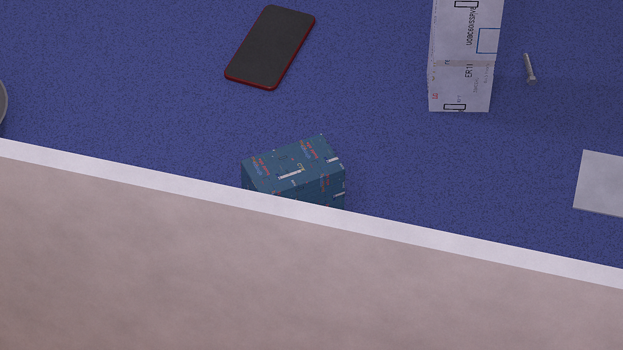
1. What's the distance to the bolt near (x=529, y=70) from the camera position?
Somewhere near 1.785 meters.
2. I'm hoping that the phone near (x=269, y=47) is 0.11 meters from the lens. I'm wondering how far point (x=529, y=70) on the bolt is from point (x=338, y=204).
My estimate is 0.423 meters.
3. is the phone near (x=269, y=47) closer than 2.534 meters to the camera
yes
